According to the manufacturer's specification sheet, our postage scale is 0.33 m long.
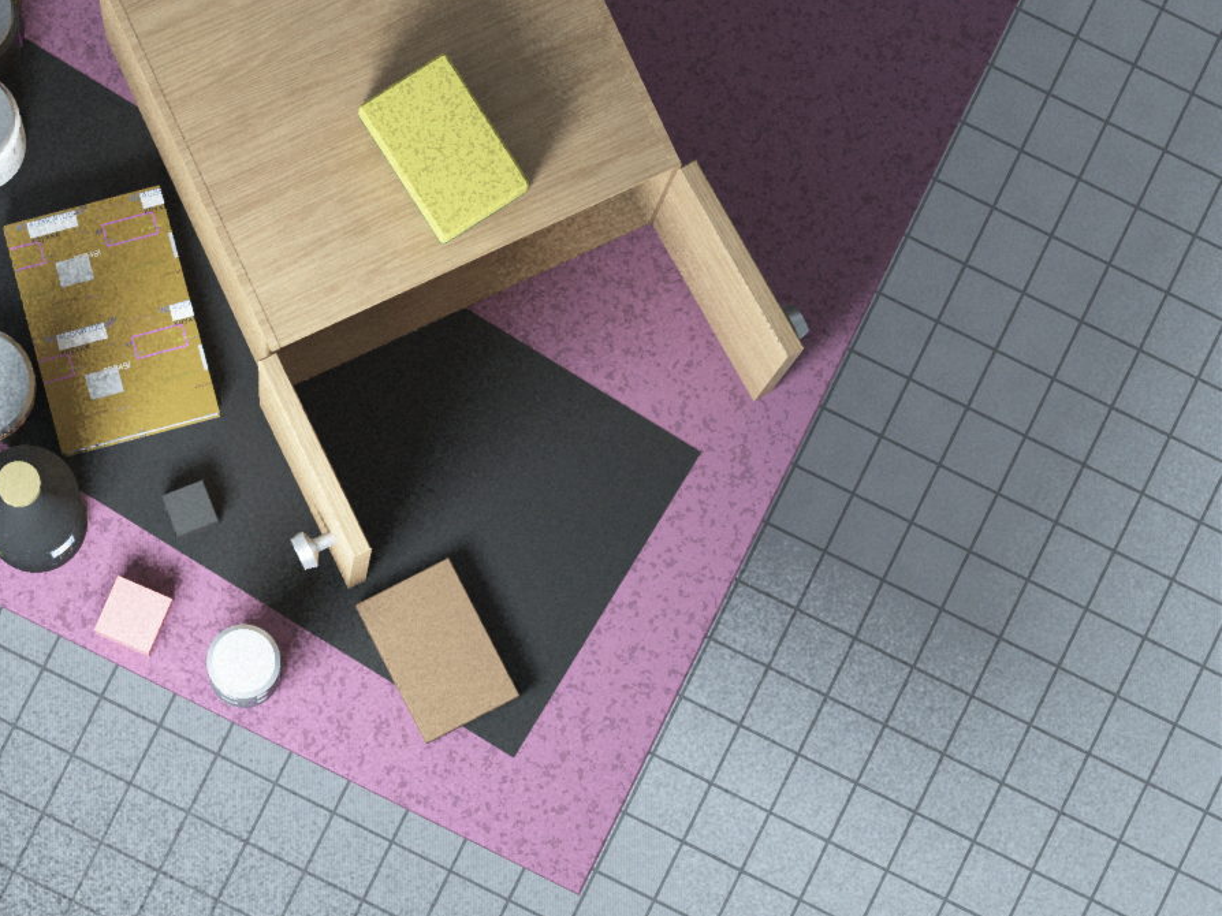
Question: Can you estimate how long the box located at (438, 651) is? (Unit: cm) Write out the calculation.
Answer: Distance ≈ 421.5 cm
Opposite edges: (402, 582), (472, 720)
Apparent span = sqrt((472 - 402)^2 + (720 - 582)^2) = 155 px
Focal length ≈ 5750 px
True span = distance * apparent span / focal length = 421.5 * 155 / 5750 = 11.4 cm
